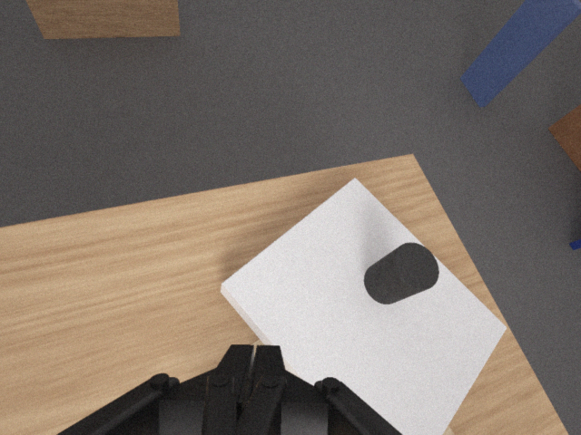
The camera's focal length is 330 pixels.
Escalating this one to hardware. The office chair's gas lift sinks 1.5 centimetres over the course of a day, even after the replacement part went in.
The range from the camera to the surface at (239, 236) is 38 centimetres.
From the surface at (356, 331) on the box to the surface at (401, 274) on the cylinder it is 8 centimetres.
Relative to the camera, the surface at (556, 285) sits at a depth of 137 centimetres.
